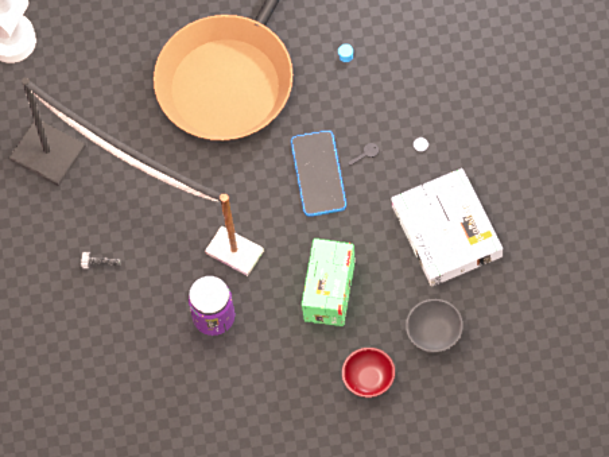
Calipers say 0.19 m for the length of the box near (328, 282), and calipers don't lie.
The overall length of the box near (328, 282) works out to 0.19 m.
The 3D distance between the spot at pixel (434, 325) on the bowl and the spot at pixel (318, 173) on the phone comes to 0.48 m.
